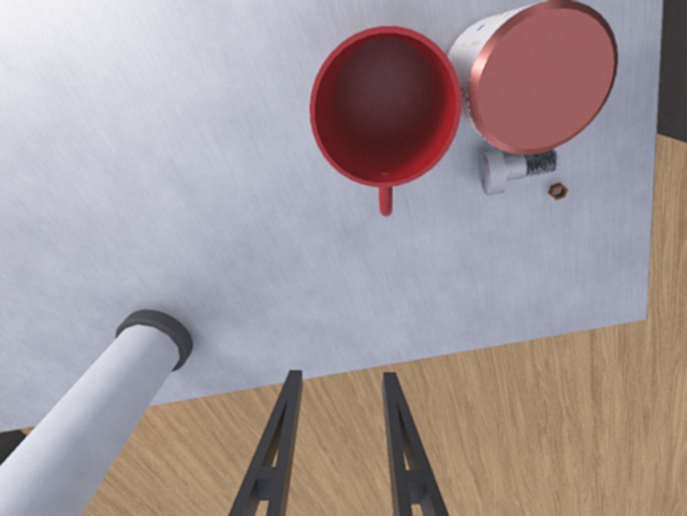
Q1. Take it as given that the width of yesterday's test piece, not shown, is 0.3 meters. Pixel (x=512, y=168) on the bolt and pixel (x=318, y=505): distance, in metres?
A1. 2.074 meters.

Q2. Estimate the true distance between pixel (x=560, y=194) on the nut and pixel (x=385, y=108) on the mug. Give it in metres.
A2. 0.173 meters.

